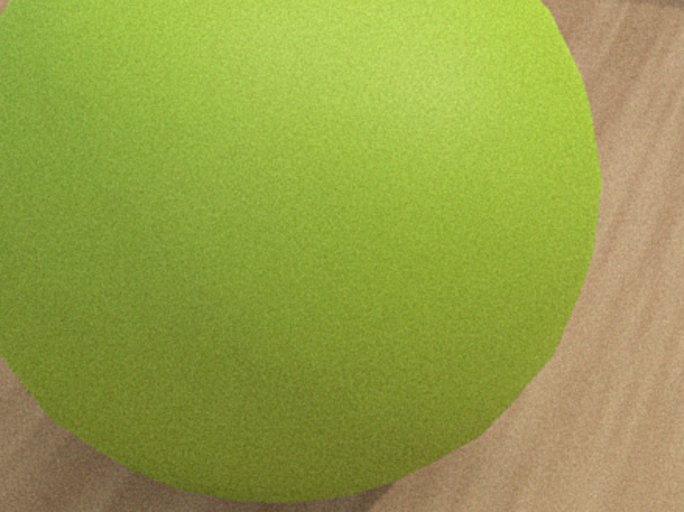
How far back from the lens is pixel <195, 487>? 0.234 m.
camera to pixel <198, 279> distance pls 0.209 m.
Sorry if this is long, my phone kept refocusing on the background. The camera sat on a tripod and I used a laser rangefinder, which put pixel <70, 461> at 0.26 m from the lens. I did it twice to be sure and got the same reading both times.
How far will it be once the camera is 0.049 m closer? 0.211 m.
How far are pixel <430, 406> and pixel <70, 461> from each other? 0.056 m.
